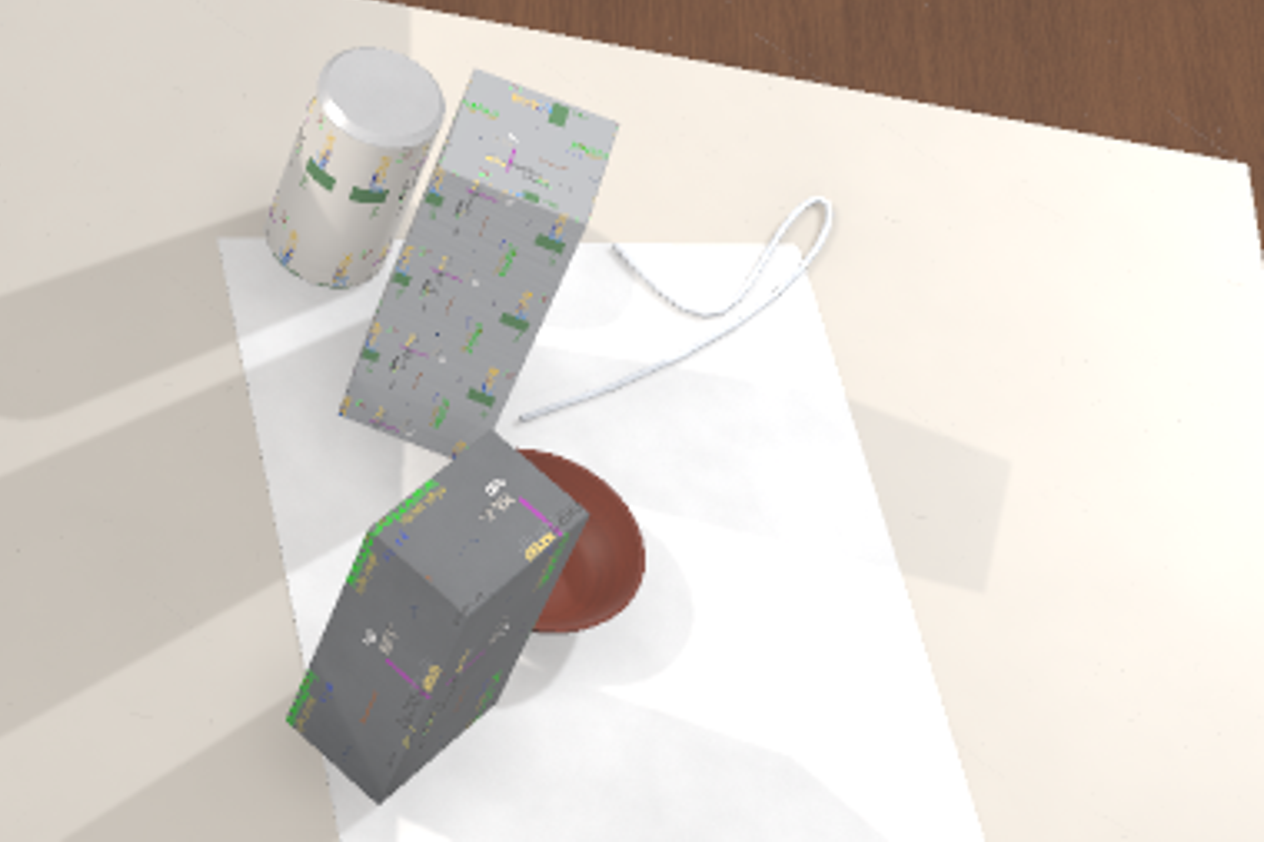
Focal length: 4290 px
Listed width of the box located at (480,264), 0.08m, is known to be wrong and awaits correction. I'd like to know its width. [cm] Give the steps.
Depth ≈ 205.1 cm
Opposite edges: (407, 240), (552, 299)
Apparent size = √((552 − 407)² + (299 − 240)²) = 157 px
True size = depth × apparent size / focal length = 205.1 × 157 / 4290 = 7.5 cm
